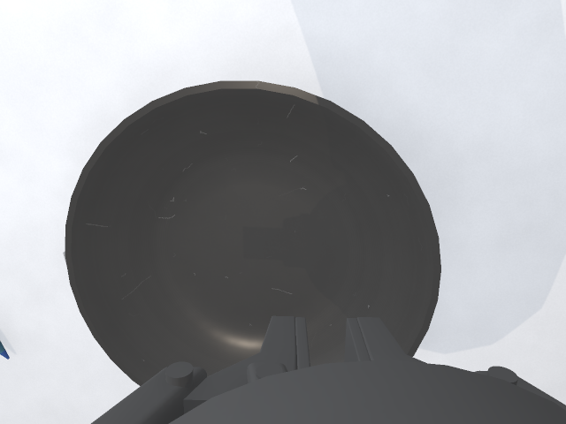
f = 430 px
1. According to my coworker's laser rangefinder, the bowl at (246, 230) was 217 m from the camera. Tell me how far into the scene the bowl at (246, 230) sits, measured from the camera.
It looks closer to 217 millimetres, so I'd double-check that 217 m.
